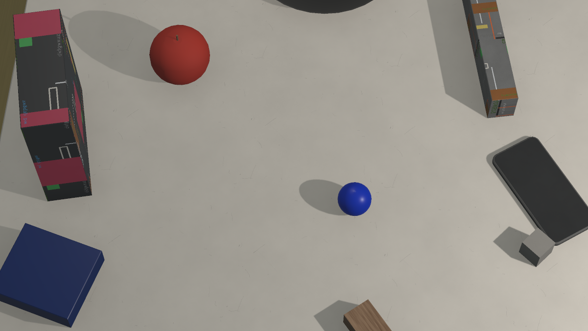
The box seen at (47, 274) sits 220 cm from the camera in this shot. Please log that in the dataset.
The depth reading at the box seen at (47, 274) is 220 cm.
